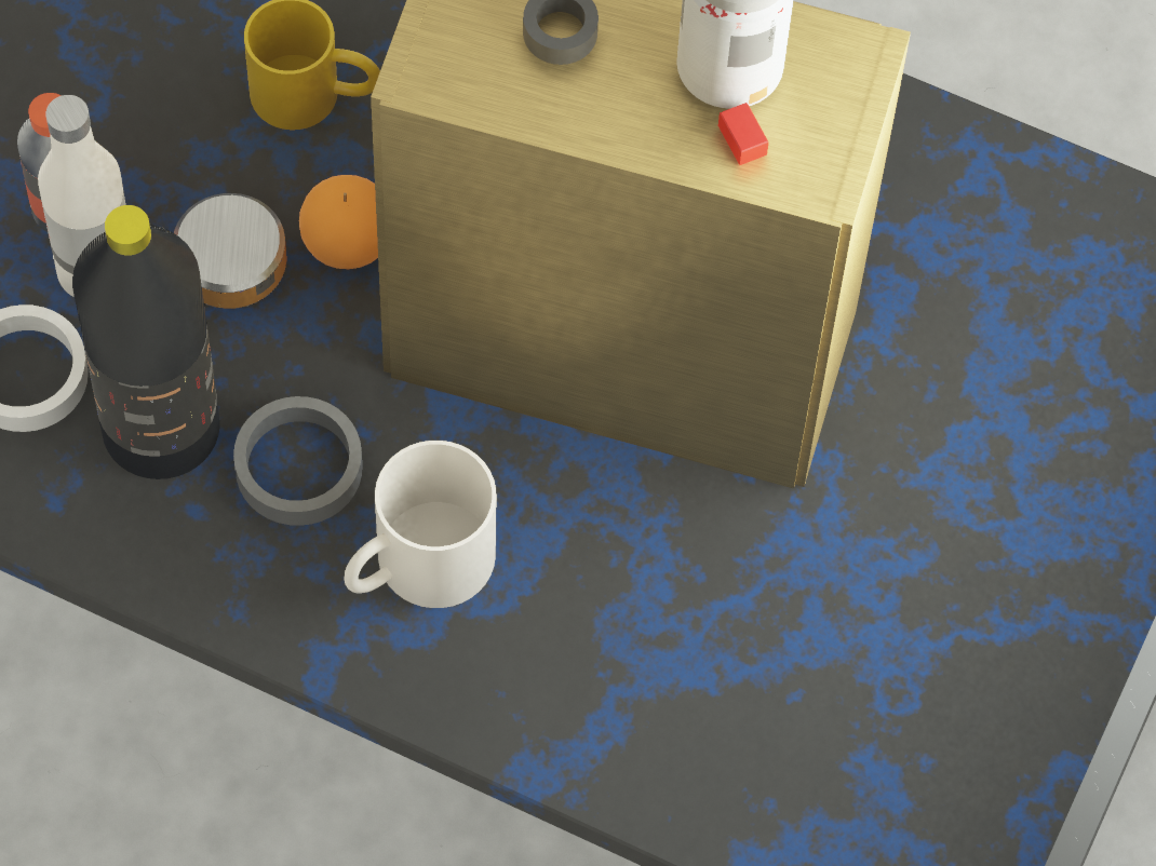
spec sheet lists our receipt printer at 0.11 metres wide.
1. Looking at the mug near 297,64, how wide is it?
Looks like 0.1 metres.
